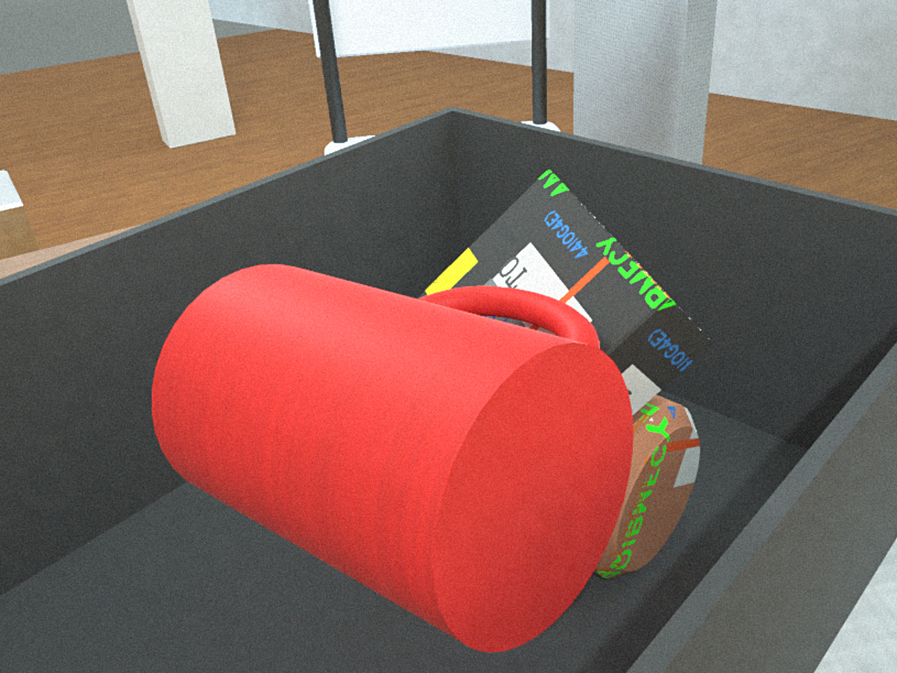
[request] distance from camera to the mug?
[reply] 18 cm
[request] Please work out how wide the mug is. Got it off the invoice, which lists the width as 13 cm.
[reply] 13 cm
